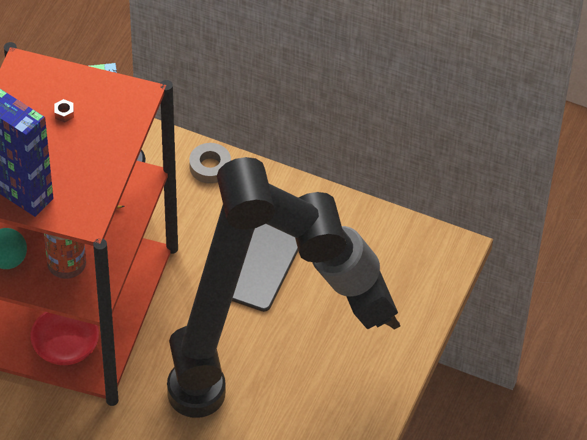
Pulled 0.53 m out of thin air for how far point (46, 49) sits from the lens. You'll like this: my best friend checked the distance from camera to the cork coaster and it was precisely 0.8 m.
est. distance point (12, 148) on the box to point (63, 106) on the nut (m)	0.21
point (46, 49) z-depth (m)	4.99
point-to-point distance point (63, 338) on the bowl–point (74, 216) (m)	0.38
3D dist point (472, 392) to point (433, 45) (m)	0.9
